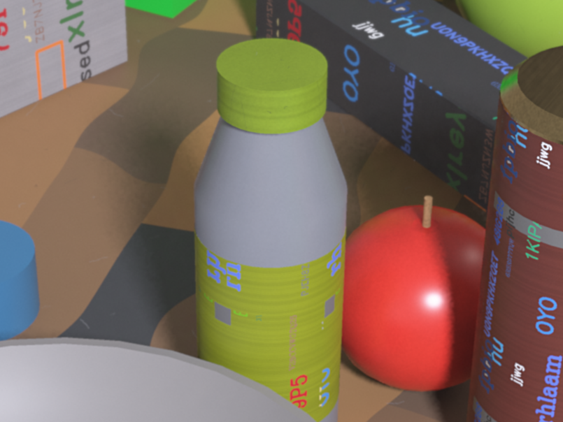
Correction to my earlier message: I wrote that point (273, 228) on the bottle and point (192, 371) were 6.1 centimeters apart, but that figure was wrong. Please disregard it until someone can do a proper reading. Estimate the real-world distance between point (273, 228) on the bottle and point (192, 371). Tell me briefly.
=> roughly 5.5 centimeters
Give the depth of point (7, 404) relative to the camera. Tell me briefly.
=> Roughly 47.6 centimeters.
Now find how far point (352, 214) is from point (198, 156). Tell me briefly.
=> 7.2 centimeters
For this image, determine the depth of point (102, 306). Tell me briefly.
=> 56.2 centimeters.
